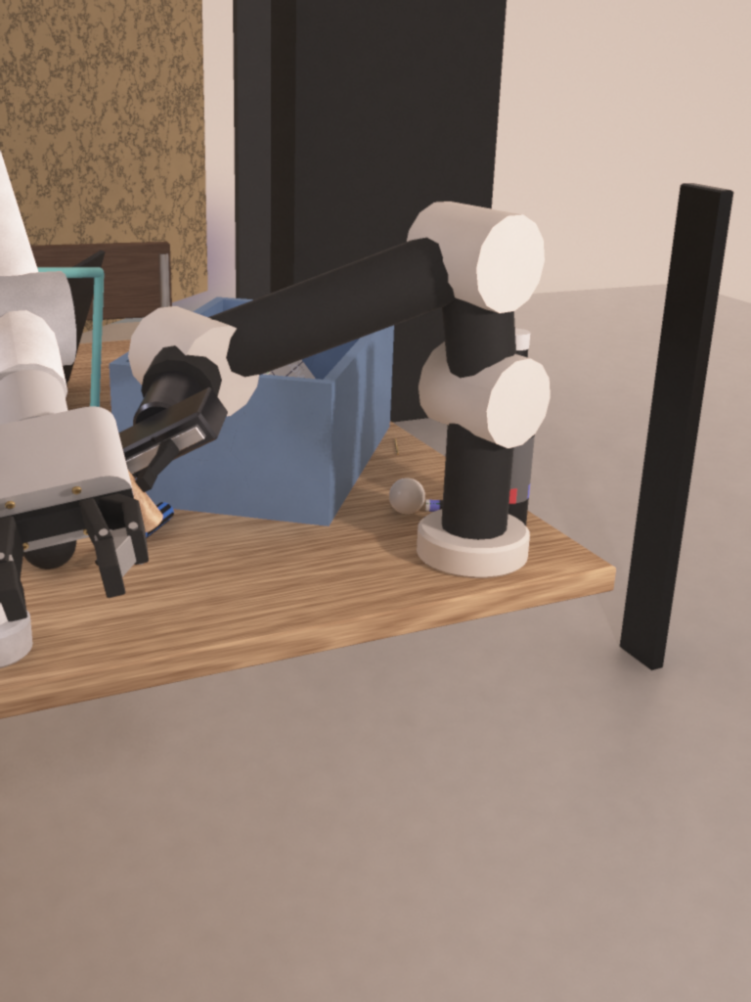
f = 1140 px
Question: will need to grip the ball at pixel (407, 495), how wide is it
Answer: Around 4 cm

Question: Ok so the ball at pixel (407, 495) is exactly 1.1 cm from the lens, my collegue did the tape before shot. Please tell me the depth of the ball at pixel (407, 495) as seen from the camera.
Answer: About 133 cm, going by the photo. Is 1.1 cm a typo?

